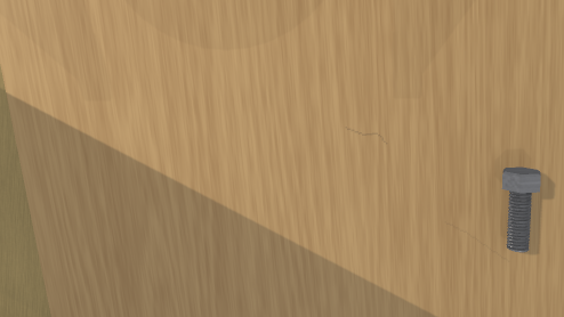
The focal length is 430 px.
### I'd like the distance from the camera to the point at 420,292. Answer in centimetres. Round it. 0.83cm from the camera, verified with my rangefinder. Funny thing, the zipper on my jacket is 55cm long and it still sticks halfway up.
Roughly 18cm. The 0.83cm figure must have the wrong number or unit.

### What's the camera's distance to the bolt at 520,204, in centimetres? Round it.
Roughly 17cm.

